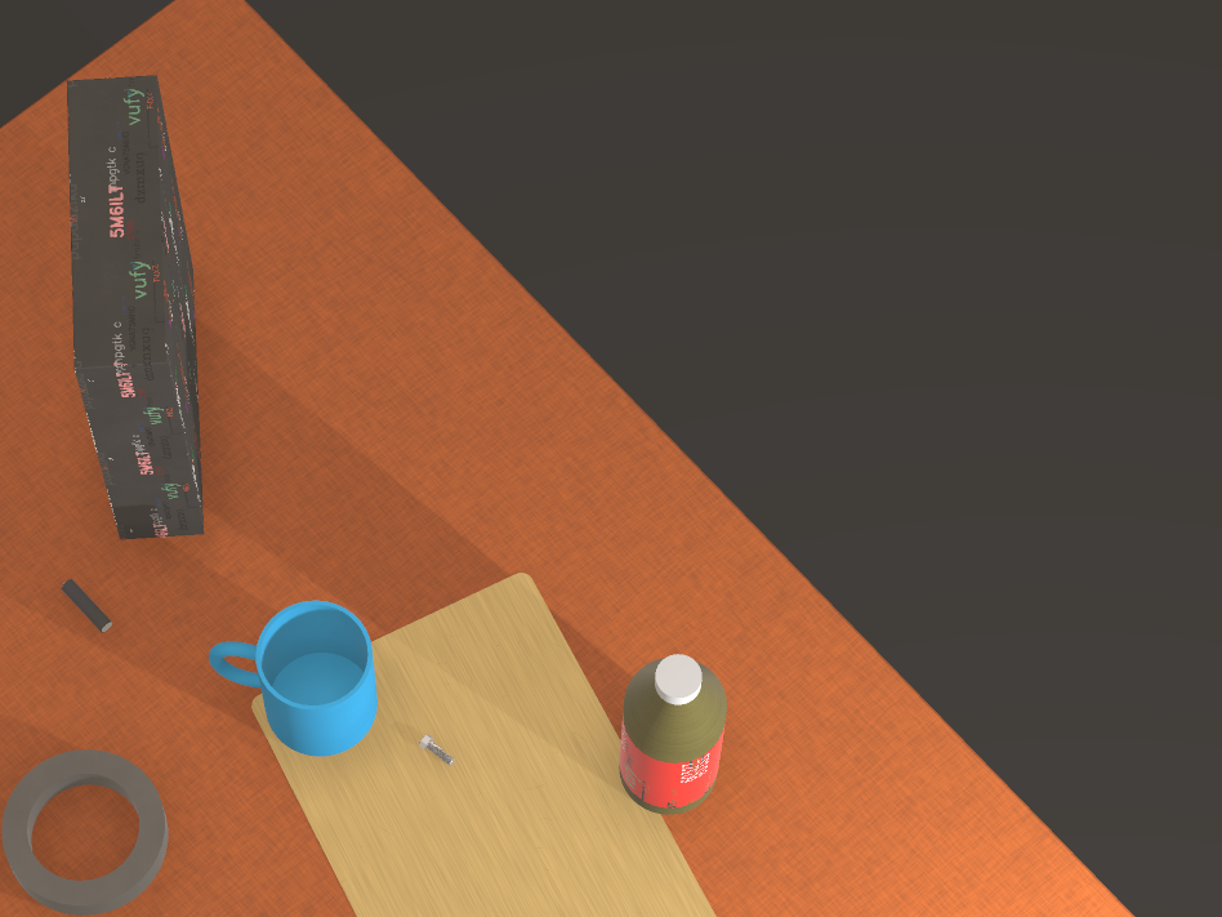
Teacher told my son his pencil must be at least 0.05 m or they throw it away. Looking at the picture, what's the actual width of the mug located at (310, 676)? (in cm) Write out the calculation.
Distance from the camera ~ 248.3 cm
Opposite edges: (267, 623), (368, 732)
Apparent size = sqrt((368 - 267)**2 + (732 - 623)**2) = 149 px
Focal length ~ 3650 px
True size = distance from the camera * apparent size / focal length = 248.3 * 149 / 3650 = 10.1 cm
